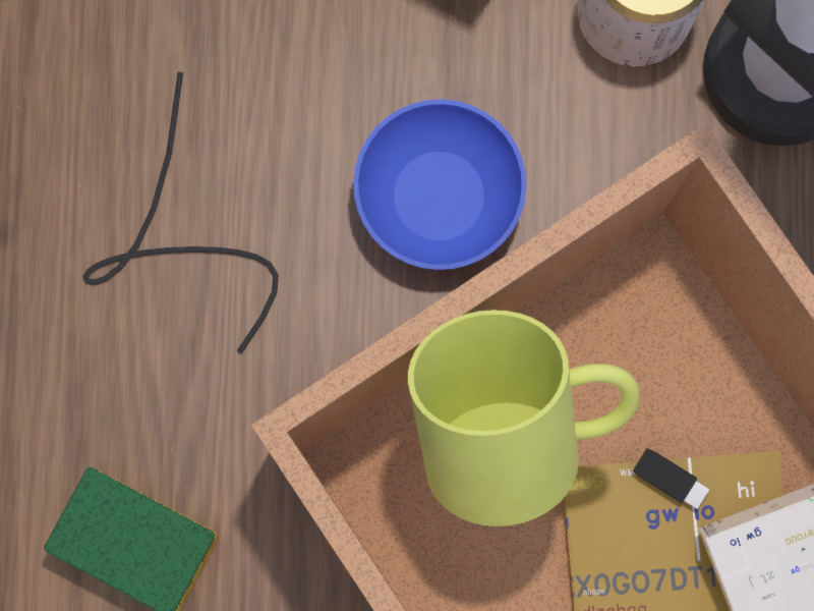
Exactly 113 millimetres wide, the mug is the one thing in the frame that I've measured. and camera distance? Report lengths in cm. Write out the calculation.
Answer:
Actual size = 11.3 cm, as given
Opposite edges: (421, 343), (576, 474)
Size in pixels = √((576 - 421)² + (474 - 343)²) = 203 px
Focal length ≈ 2090 px
Distance from the camera = focal length × actual size / size in pixels = 2090 × 11.3 / 203 = 116.3 cm
